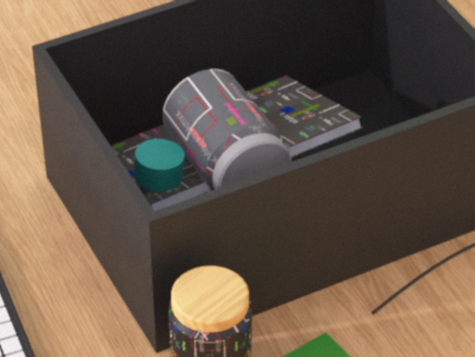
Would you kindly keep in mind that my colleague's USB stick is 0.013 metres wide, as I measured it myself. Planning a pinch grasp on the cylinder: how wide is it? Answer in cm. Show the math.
Depth: about 152.6 cm
Opposite edges: (134, 165), (183, 165)
Apparent size = 183 - 134 = 49 px
Focal length: about 1700 px
True size = depth * apparent size / focal length = 152.6 * 49 / 1700 = 4.4 cm
